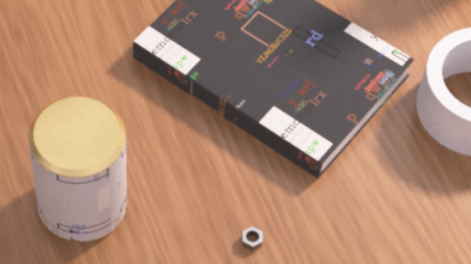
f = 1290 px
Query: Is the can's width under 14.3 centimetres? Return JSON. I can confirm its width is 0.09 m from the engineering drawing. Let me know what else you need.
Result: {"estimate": true}
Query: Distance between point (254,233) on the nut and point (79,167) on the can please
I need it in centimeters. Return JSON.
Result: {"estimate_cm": 22.1}
